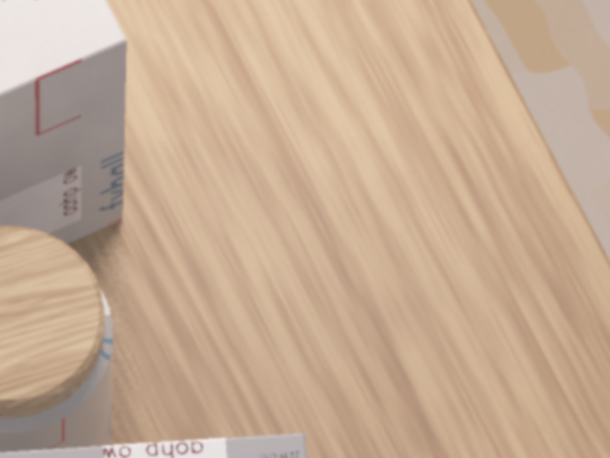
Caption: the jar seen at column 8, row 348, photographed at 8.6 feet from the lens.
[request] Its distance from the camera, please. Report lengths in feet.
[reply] 8.6 feet
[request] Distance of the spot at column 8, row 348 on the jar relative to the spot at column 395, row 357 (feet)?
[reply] Approx. 0.8 feet
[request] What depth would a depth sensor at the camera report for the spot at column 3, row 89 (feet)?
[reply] Approx. 8.6 feet
